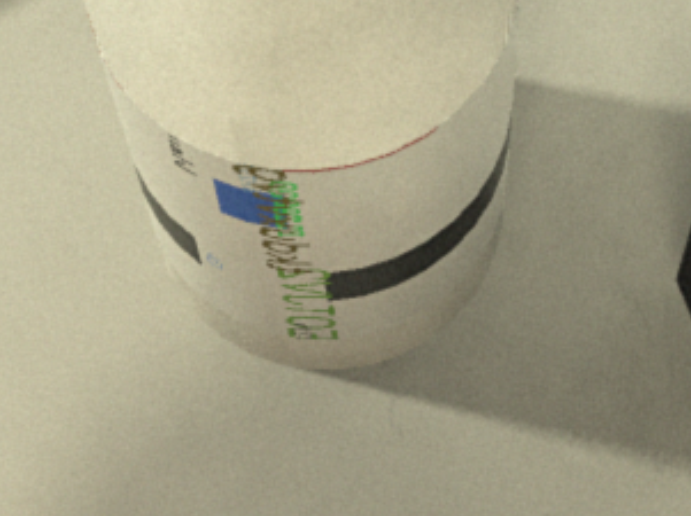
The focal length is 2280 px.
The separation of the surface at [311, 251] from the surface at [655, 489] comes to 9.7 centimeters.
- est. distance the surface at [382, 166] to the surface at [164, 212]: 6.2 centimeters
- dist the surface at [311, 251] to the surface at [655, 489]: 9.7 centimeters
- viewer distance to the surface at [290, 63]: 33.8 centimeters
